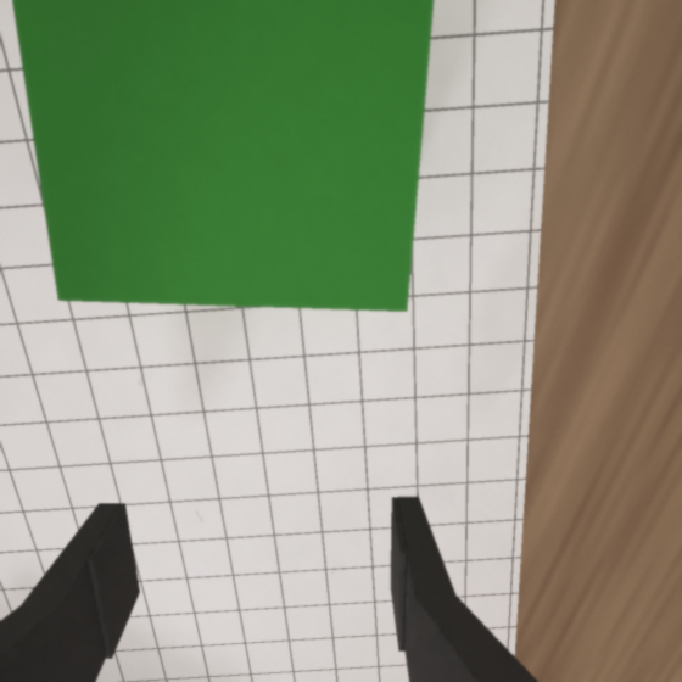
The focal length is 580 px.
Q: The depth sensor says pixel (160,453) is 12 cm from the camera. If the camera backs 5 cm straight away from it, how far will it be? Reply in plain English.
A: Going by the figure you gave, it's 17 cm.
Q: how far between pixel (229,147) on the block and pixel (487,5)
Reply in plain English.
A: 5.6 cm
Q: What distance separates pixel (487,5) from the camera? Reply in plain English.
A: It's 9 cm away.
